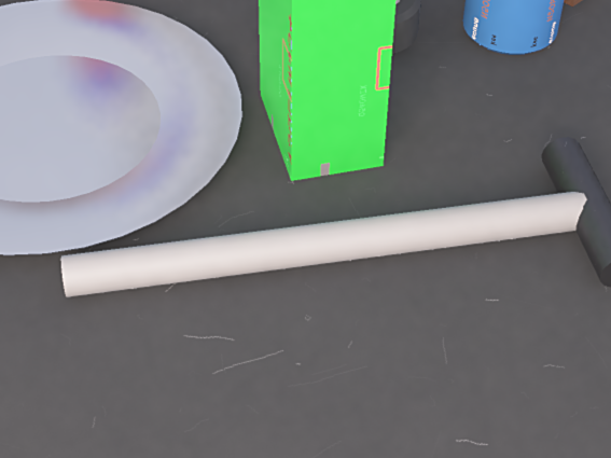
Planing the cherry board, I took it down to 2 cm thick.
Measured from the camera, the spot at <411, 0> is 88 cm away.
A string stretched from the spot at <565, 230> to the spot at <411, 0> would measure 23 cm.
